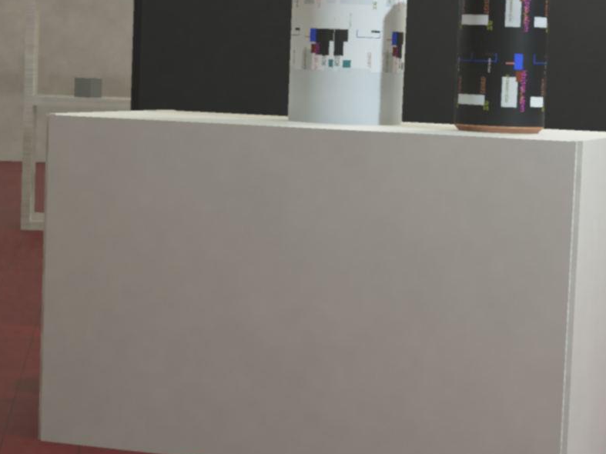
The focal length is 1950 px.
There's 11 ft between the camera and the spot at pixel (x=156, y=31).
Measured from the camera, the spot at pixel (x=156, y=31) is 11 ft away.
